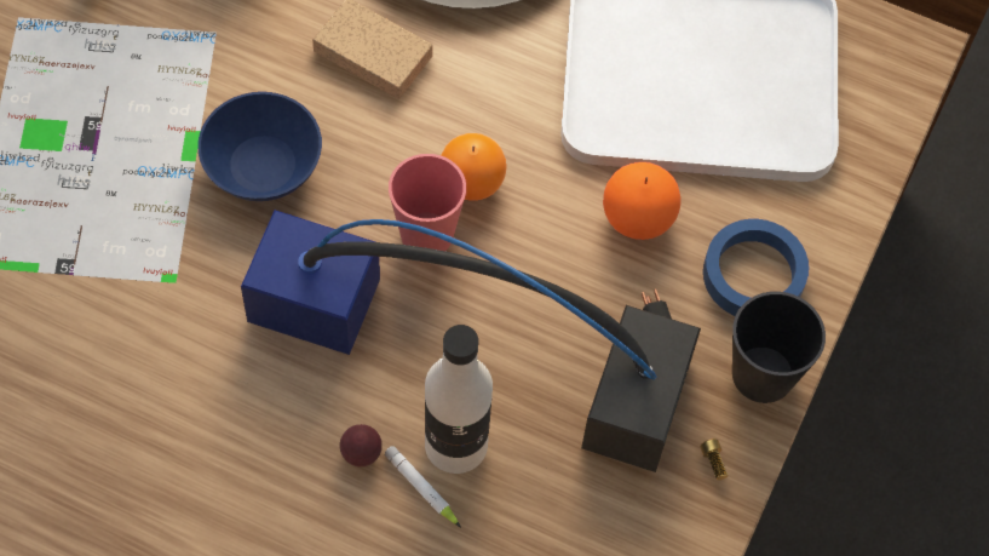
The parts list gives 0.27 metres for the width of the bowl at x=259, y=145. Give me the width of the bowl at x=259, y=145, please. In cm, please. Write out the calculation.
True size ≈ 27.0 cm, as given
No estimate is needed, so the answer is 27.0 cm.
